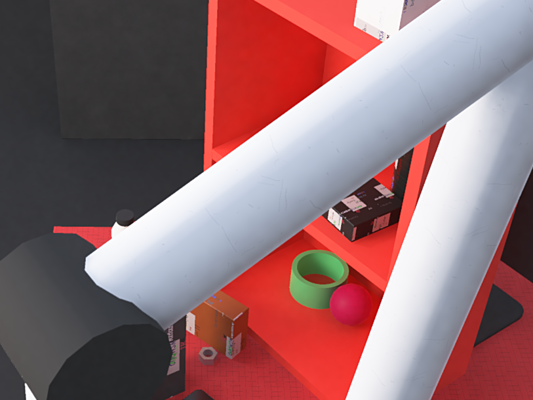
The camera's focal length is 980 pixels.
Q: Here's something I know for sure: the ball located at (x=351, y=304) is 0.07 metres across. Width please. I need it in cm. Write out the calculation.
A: Real size ≈ 7.0 cm (given)
Answer: 7.0 cm
